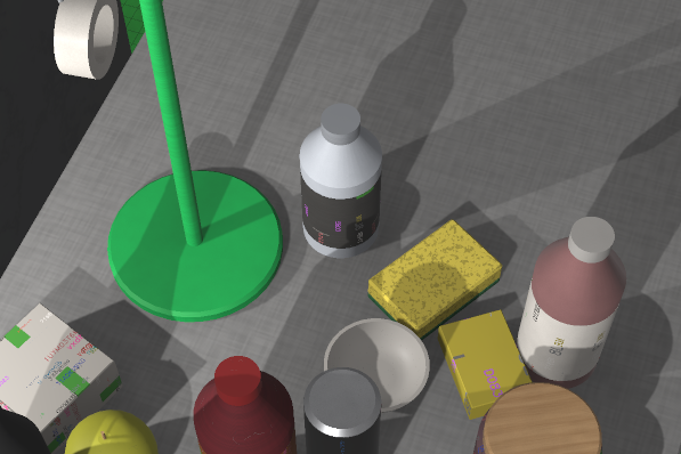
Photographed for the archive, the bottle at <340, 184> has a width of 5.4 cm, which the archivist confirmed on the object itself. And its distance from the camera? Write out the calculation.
Real span ≈ 5.4 cm (your figure)
Opposite edges: (301, 180), (380, 180)
Span in pixels = 380 - 301 = 79 px
Focal length ≈ 1280 px
Depth = focal length · real span / span in pixels = 1280 · 5.4 / 79 = 87.5 cm
